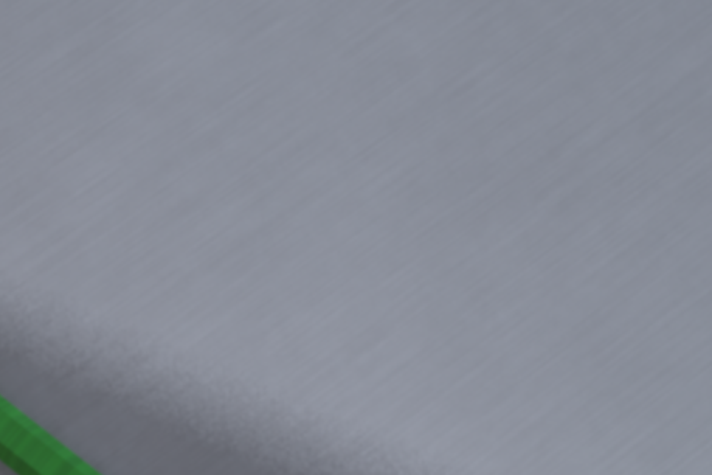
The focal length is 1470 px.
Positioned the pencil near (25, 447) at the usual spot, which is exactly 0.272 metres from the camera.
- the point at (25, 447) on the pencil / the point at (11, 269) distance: 0.04 metres
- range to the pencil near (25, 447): 0.272 metres
